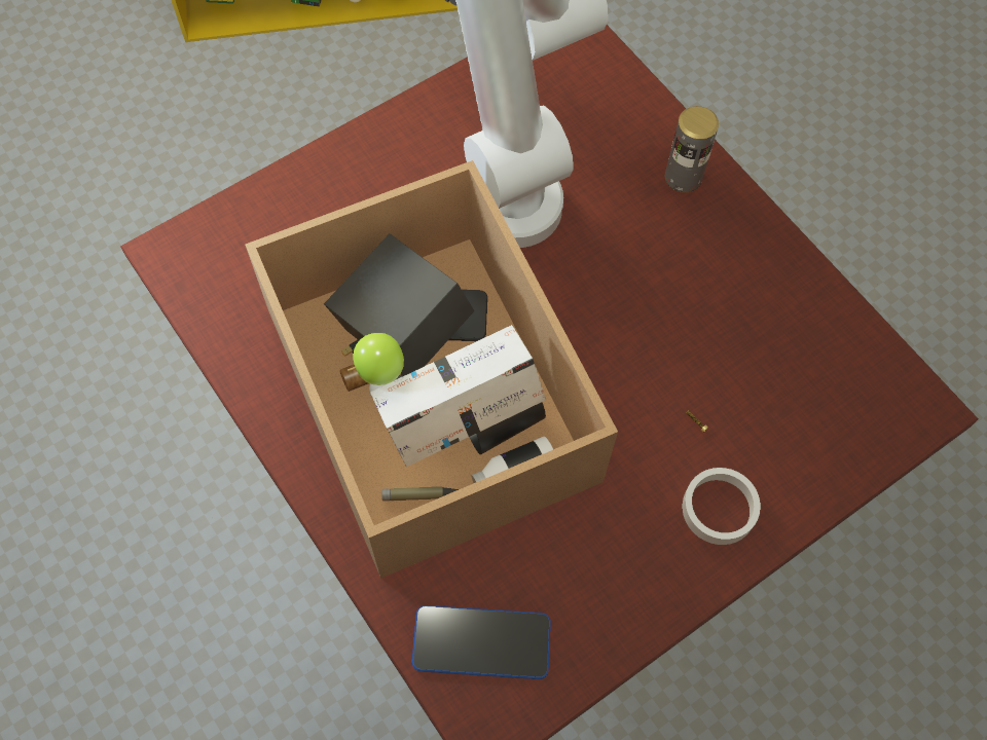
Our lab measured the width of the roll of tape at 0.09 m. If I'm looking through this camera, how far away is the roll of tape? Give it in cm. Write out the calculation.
Real size = 9.0 cm (from the question)
Edge pixels: (693, 478), (747, 532)
Size in the image = √((747 - 693)² + (532 - 478)²) = 76 px
Focal length ≈ 1160 px
Distance = focal length × real size / size in the image = 1160 × 9.0 / 76 = 137.4 cm
